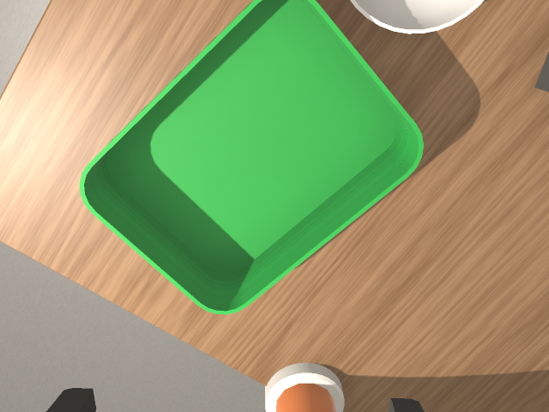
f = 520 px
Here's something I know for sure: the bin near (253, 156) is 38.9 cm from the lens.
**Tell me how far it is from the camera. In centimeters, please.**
38.9

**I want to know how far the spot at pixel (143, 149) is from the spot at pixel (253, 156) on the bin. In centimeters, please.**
8.1

